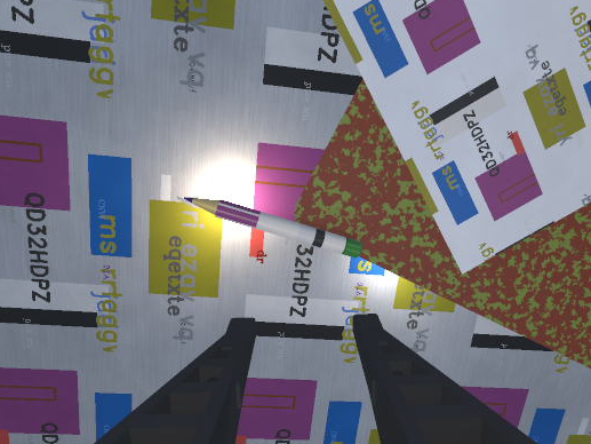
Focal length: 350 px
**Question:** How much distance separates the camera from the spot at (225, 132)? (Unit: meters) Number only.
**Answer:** 0.19

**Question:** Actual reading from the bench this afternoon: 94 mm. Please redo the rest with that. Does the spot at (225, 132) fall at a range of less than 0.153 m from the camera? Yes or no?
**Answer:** yes

